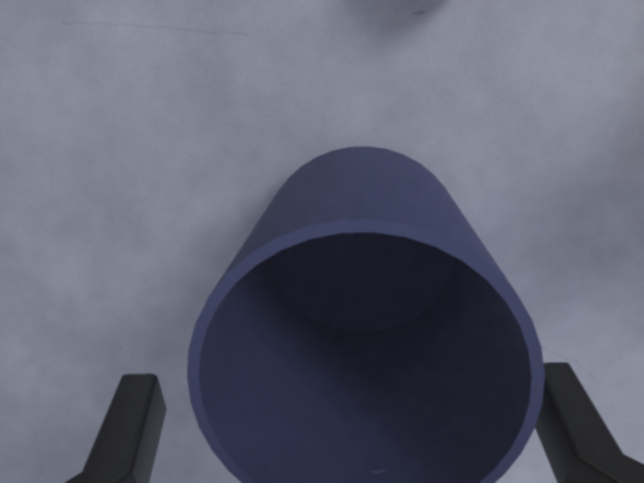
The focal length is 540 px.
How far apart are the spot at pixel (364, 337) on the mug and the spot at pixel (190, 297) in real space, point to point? Around 82 millimeters.
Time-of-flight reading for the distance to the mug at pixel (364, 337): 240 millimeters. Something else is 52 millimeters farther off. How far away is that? 292 millimeters.
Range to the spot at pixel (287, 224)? Around 129 millimeters.
